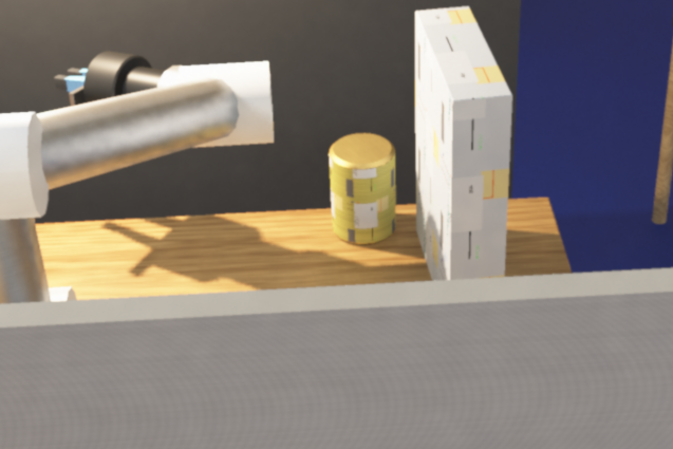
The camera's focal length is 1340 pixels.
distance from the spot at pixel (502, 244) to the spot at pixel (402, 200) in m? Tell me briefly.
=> I get 0.6 metres.
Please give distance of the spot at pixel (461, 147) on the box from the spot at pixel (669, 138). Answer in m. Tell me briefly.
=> Roughly 1.4 metres.
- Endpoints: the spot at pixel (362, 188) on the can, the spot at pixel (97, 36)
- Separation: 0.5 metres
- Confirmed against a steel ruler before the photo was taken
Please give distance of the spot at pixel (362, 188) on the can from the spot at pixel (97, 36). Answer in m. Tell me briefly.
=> 0.5 metres
